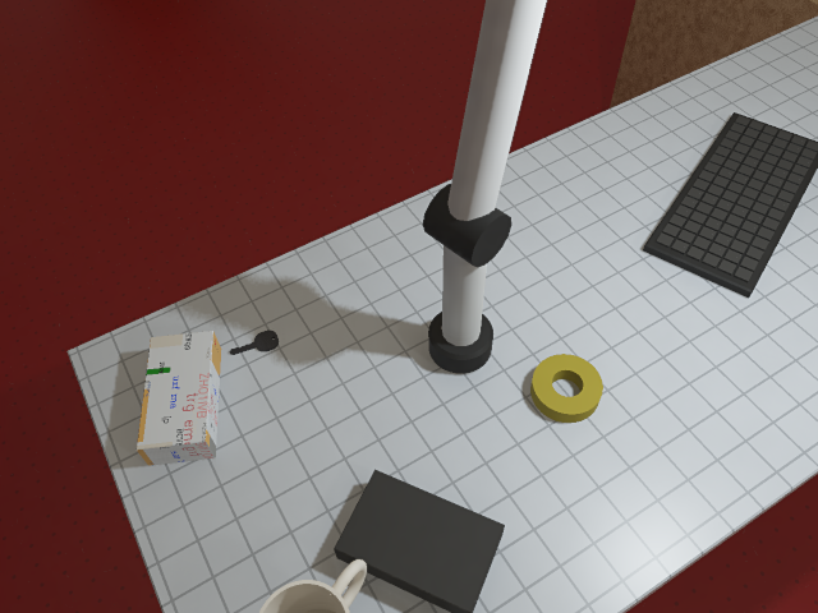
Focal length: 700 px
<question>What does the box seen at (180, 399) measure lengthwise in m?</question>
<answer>Roughly 0.136 metres.</answer>
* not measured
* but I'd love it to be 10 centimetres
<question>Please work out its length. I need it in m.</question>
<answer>Roughly 0.136 metres.</answer>
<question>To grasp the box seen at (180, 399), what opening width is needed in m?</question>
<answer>Roughly 0.072 metres.</answer>
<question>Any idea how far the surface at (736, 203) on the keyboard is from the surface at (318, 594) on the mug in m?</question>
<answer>Roughly 0.675 metres.</answer>
